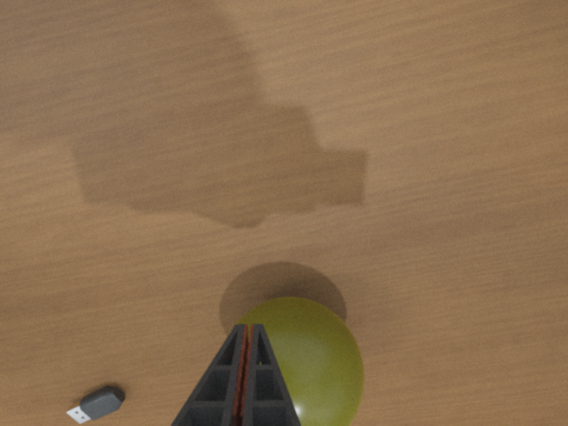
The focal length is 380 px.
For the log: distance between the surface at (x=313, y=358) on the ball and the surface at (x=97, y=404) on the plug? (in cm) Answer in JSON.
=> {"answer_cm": 15.1}
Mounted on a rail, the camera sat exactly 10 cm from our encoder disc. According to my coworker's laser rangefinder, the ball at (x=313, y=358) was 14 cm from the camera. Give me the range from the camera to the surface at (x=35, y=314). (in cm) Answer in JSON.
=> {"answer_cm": 19.6}
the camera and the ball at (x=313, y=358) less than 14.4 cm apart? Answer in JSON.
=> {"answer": true}
